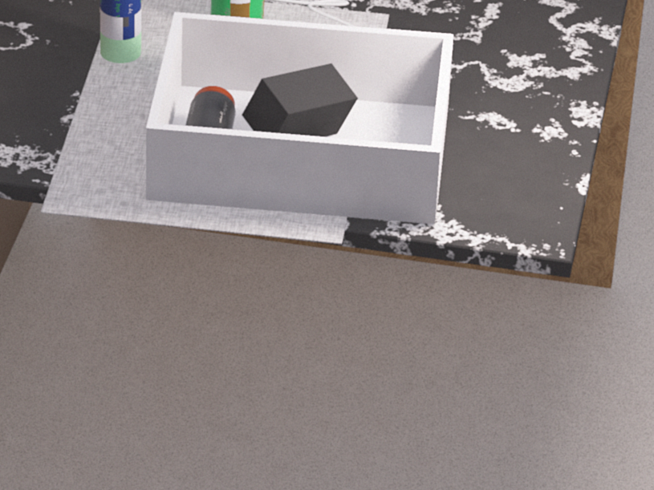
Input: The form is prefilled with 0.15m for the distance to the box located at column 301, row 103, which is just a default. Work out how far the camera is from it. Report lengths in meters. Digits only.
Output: 4.41
